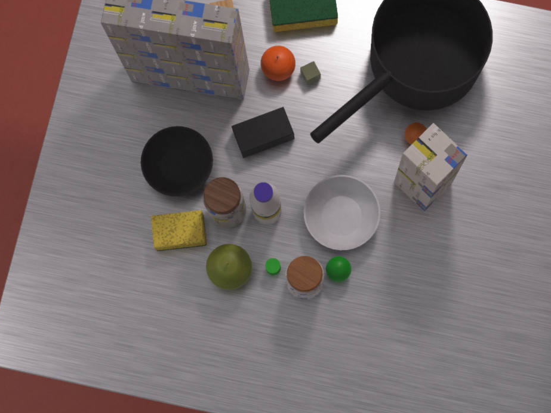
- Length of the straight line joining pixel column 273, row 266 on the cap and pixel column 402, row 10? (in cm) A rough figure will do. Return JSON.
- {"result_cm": 51}
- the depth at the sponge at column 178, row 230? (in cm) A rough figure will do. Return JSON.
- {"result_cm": 190}
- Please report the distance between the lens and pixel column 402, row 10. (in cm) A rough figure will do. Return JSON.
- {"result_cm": 200}
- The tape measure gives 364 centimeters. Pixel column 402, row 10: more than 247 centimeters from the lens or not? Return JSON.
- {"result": true}
